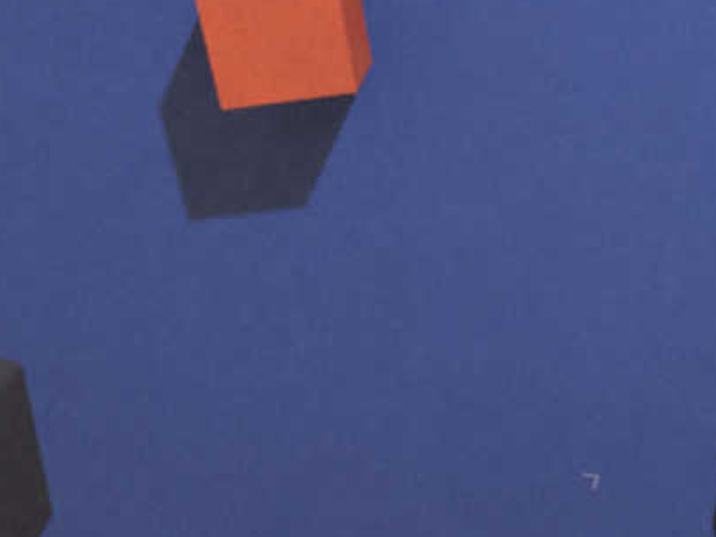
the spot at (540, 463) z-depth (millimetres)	199
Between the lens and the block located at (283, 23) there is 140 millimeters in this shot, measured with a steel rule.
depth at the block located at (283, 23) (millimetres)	140
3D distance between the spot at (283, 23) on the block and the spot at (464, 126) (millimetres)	42
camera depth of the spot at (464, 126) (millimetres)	166
